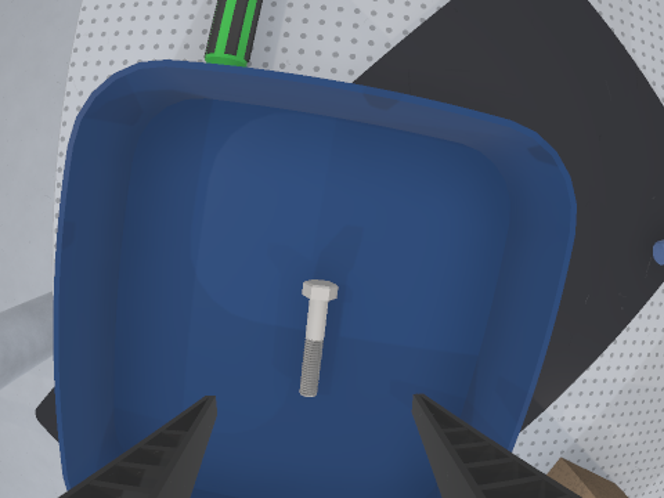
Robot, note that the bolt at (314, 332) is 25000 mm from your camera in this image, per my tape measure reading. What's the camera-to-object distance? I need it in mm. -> Roughly 223 mm. The 25000 mm figure must have the wrong number or unit.
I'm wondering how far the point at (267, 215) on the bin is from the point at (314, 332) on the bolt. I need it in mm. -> 66 mm
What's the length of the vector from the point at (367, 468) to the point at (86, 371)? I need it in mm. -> 173 mm
